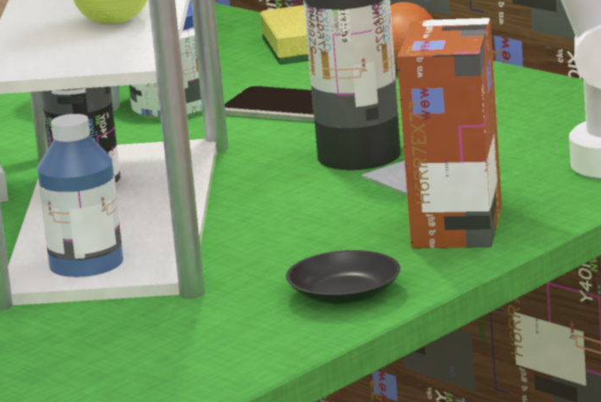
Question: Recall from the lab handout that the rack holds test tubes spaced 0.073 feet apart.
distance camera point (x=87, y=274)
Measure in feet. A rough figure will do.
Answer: 7 feet or so.

